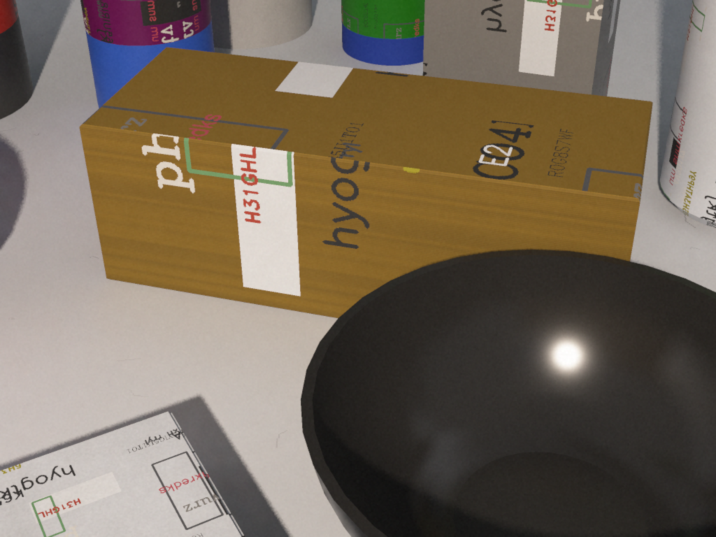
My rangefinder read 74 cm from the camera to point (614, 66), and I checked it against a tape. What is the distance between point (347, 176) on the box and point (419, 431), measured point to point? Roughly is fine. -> 12 cm
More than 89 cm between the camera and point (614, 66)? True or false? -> False
